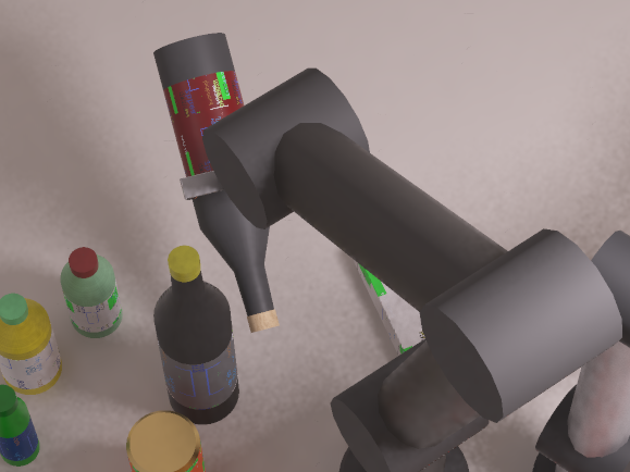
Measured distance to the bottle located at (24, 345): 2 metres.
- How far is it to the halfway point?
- It works out to 1 metre.
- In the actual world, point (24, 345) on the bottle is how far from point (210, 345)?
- Taking depth into account, point (24, 345) on the bottle and point (210, 345) are 0.21 metres apart.
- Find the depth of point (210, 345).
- The distance from the camera to point (210, 345) is 1.91 metres.
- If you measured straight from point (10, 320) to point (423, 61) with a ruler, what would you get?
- Straight-line distance, point (10, 320) to point (423, 61): 0.62 metres.
